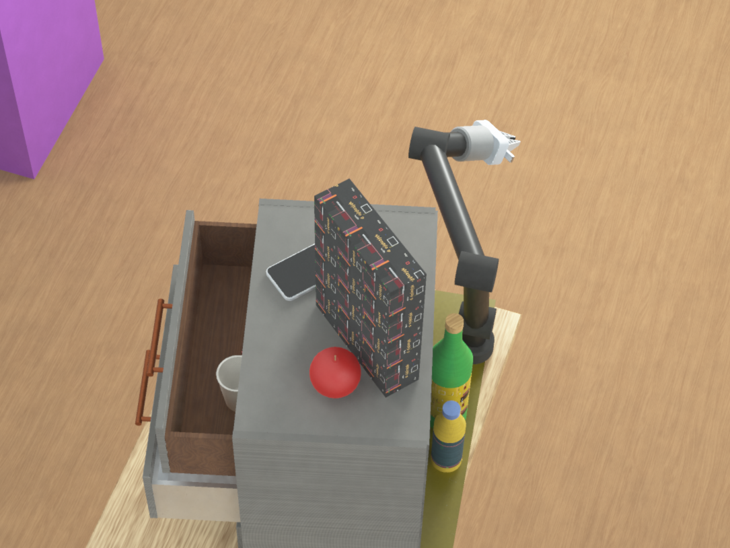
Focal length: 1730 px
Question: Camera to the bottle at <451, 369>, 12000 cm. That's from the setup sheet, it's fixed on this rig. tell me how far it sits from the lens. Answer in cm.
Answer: I think there's been a mix-up: it looks like 292 cm, not 12000 cm.

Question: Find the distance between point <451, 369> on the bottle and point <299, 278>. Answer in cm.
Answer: around 38 cm

